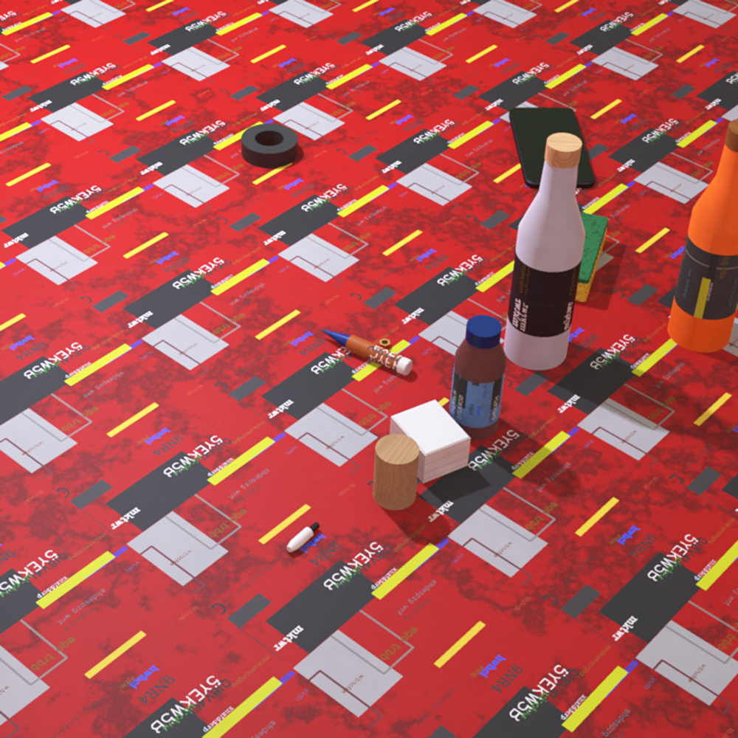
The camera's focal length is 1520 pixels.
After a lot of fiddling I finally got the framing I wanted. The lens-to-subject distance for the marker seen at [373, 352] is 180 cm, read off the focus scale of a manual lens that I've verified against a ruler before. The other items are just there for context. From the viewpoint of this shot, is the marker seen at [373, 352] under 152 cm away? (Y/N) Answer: N.
